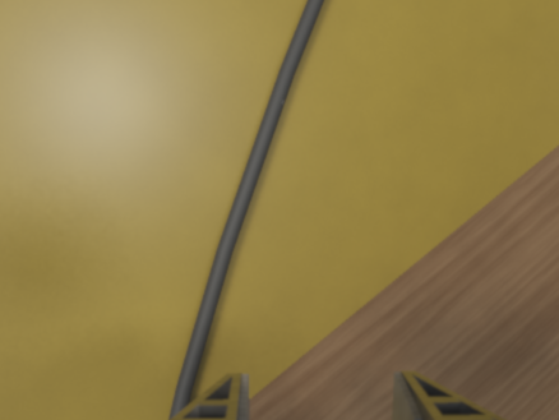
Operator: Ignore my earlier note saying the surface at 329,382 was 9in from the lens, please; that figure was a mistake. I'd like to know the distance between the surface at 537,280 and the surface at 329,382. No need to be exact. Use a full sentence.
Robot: As the crow flies, the surface at 537,280 to the surface at 329,382 is 4in.
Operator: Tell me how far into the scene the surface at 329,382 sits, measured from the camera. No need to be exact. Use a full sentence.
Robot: The range from the camera to the surface at 329,382 is 8in.
